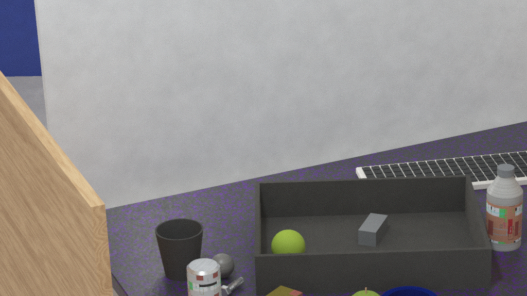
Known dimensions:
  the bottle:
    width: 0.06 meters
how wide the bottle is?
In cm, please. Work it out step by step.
True span ≈ 6.0 cm (your figure)
There's nothing to calculate: the width is 6.0 cm.
